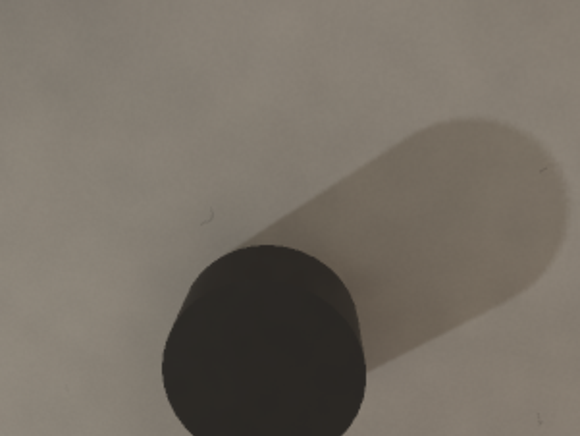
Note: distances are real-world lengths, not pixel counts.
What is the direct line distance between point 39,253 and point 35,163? 20 millimeters.
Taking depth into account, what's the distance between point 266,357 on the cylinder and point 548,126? 66 millimeters.
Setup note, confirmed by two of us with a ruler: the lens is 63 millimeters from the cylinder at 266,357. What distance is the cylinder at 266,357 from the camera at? 63 millimeters.
